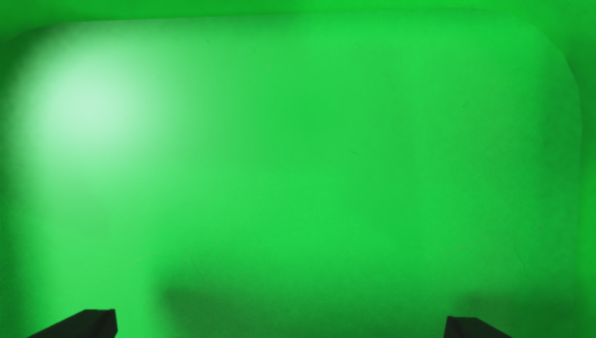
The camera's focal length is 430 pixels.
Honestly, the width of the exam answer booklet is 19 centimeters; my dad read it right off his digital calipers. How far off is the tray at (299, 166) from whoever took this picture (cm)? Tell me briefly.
Around 12.8 cm.
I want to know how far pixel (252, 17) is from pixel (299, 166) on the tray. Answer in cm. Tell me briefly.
Looks like 4.5 cm.
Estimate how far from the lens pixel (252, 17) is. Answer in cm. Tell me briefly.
Somewhere near 12.3 cm.
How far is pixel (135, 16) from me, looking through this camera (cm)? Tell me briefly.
About 11.9 cm.
